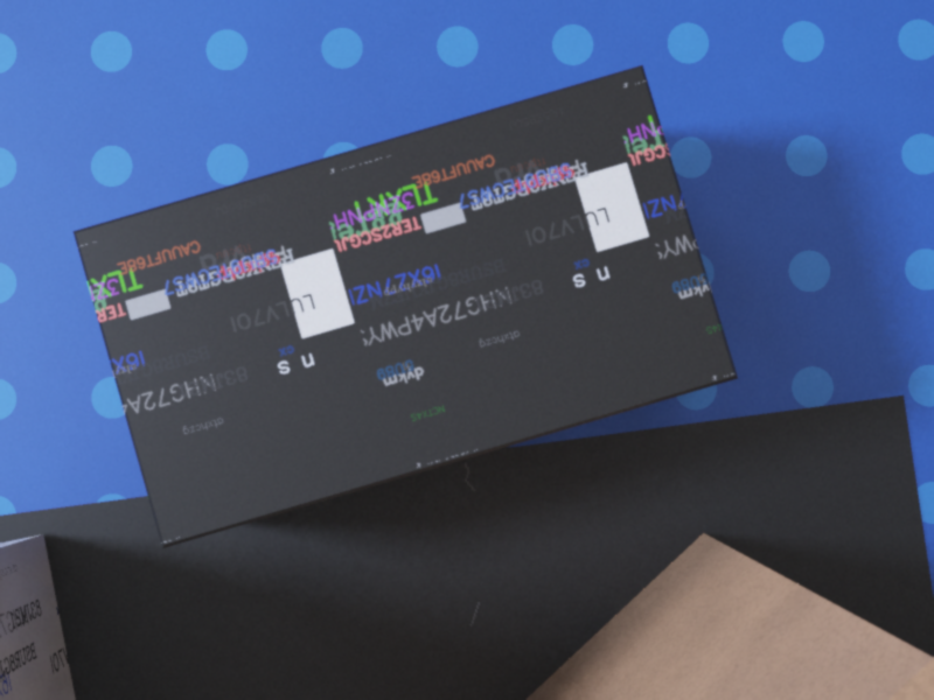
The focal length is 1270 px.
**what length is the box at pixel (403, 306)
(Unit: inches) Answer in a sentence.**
The overall length of the box at pixel (403, 306) works out to 5.1 inches.

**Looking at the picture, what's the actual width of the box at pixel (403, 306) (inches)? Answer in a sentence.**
The width of the box at pixel (403, 306) is 2.8 inches.

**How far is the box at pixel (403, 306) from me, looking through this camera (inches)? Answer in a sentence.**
Seen from the camera, the box at pixel (403, 306) lies at a depth of 11 inches.

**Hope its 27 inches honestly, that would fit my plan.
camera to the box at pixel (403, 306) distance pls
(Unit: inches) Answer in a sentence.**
The distance from the camera to the box at pixel (403, 306) is 11 inches.

